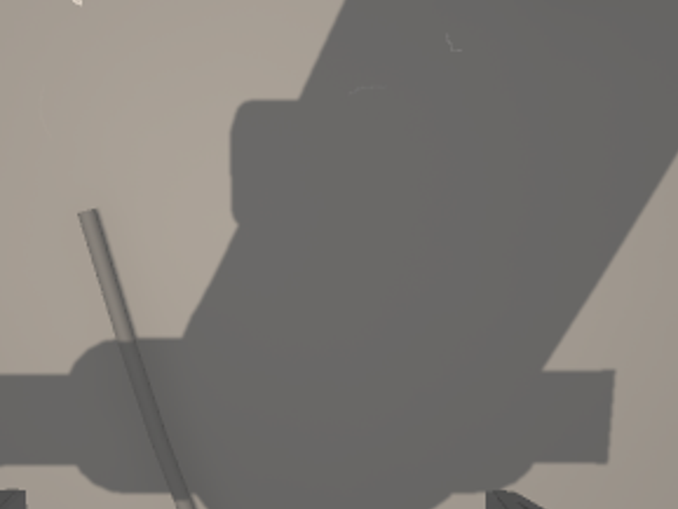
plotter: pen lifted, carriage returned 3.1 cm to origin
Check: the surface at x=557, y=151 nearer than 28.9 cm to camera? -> Yes.
